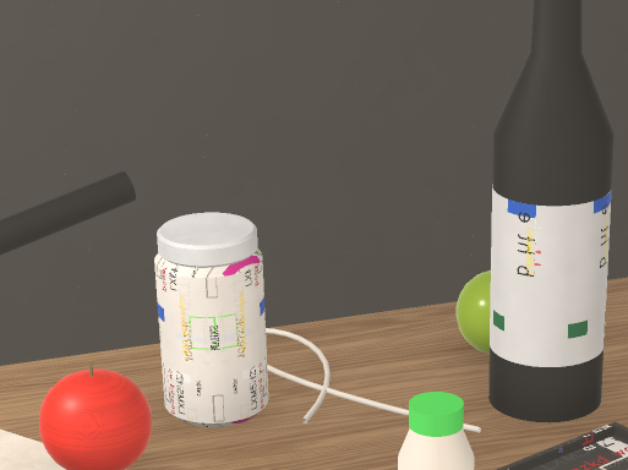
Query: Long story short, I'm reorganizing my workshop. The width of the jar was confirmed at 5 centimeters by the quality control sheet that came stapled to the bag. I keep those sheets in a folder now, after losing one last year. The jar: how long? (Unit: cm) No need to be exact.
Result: 10 centimeters end to end.
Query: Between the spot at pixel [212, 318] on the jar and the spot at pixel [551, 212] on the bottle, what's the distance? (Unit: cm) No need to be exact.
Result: 16 centimeters
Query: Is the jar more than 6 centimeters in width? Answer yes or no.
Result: no
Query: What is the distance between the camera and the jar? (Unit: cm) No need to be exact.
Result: The depth is 90 centimeters.
